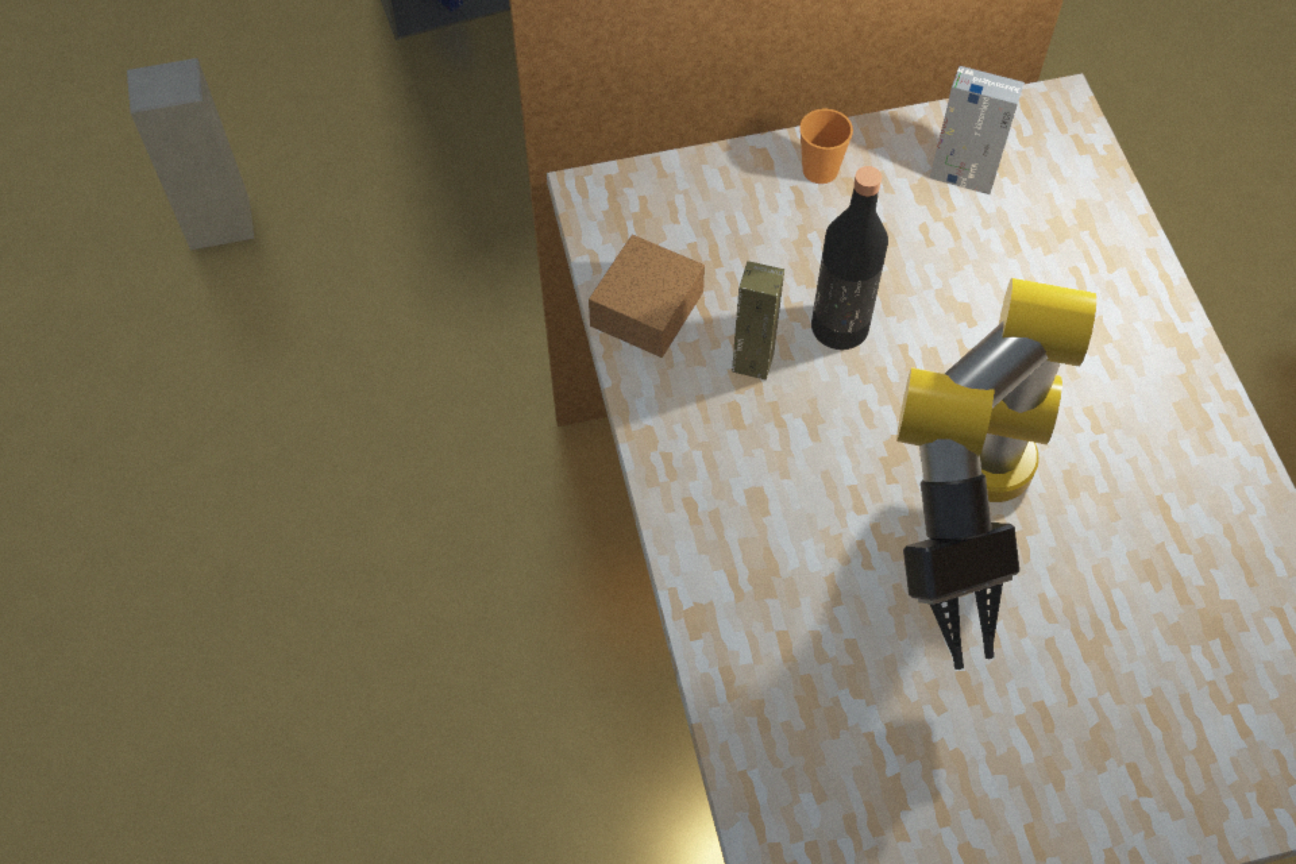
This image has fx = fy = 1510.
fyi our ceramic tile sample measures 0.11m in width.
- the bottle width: 0.07m.
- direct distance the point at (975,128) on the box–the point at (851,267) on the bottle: 0.33m.
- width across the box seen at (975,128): 0.08m.
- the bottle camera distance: 1.8m.
